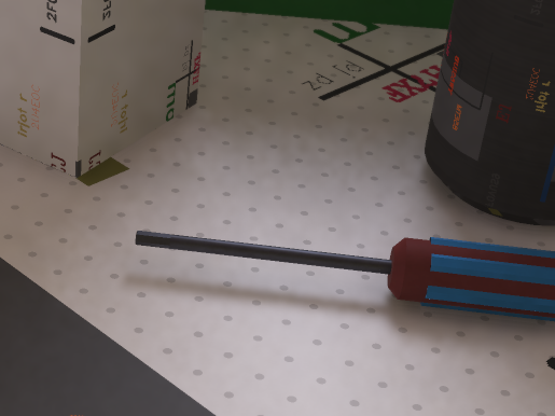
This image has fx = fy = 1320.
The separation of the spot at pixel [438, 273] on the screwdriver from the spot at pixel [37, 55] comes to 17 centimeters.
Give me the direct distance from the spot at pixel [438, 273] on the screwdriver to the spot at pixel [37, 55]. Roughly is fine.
17 centimeters

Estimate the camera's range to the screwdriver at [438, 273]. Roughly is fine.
45 centimeters

